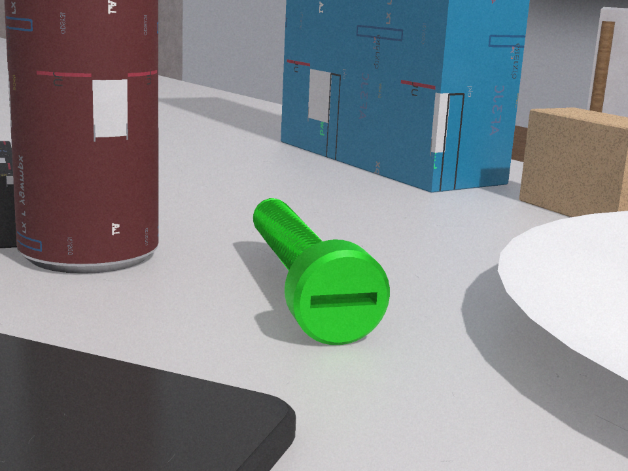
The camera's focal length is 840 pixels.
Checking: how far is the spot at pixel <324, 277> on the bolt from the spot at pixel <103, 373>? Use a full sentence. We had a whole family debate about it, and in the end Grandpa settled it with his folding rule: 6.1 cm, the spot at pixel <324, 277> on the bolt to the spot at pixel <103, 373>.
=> The vector from the spot at pixel <324, 277> on the bolt to the spot at pixel <103, 373> has a length of 6.1 cm.
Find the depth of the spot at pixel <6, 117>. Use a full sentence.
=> The distance from the camera to the spot at pixel <6, 117> is 55.5 cm.
